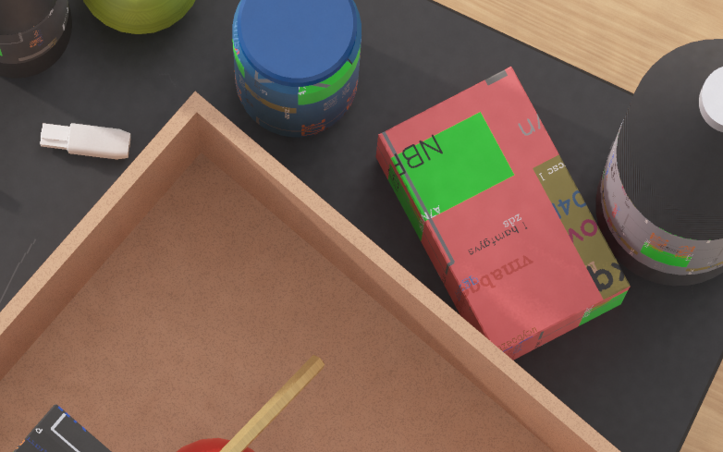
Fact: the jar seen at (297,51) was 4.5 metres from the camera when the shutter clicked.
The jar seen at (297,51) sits 4.5 metres from the camera.
